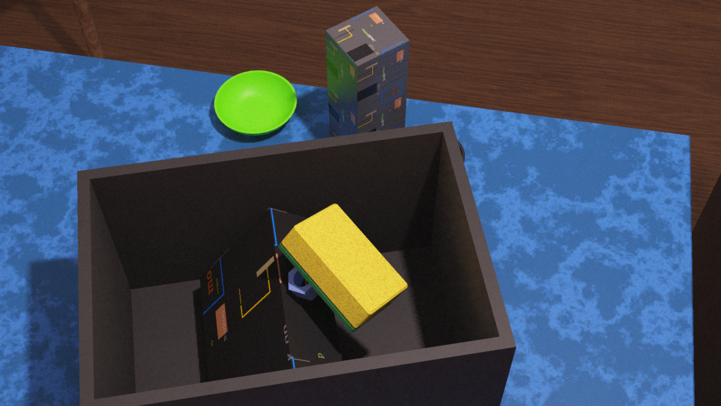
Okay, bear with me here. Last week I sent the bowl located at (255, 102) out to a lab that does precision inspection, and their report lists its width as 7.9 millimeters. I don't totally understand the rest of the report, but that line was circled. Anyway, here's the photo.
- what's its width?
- 7.9 millimeters can't be right. It looks like about 106 millimeters.
